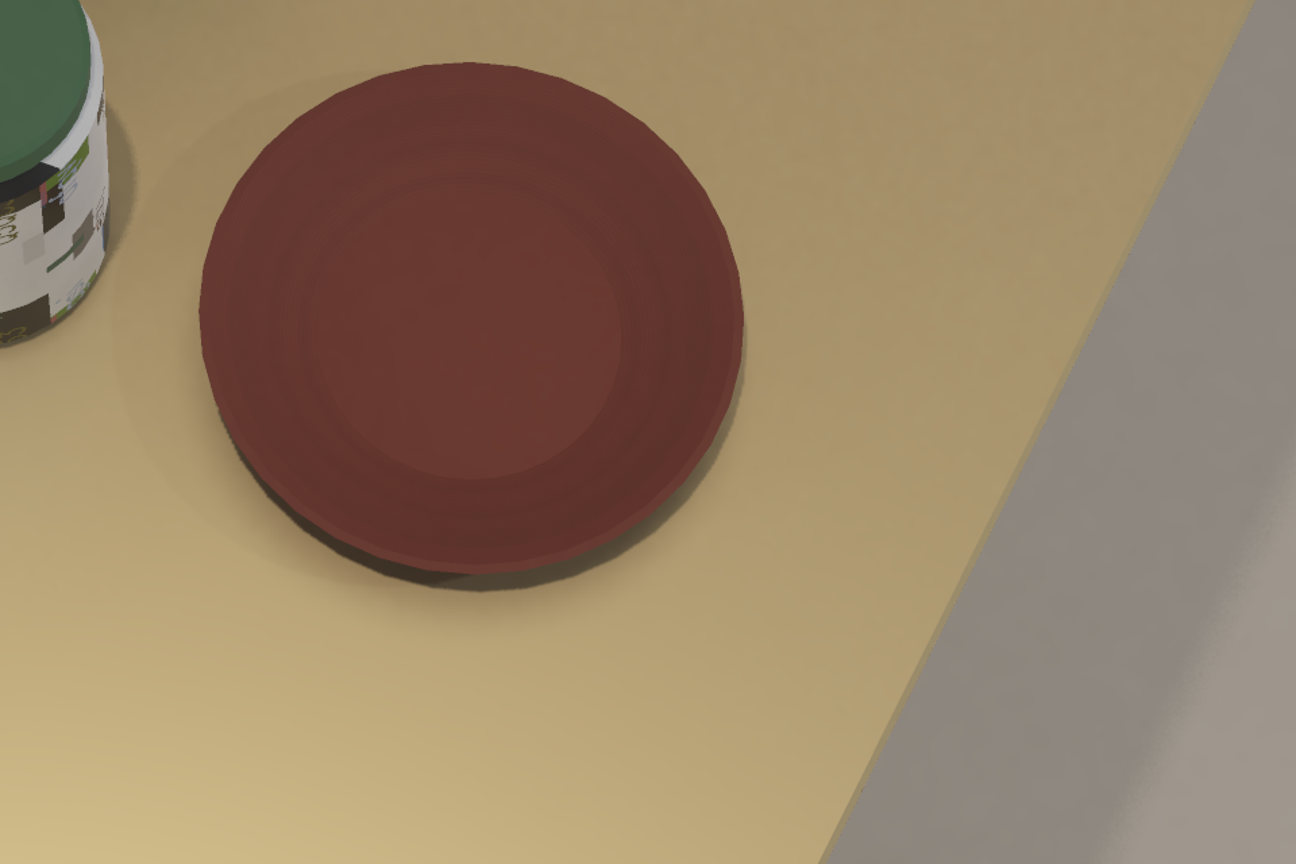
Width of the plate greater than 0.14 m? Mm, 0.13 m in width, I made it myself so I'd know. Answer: no
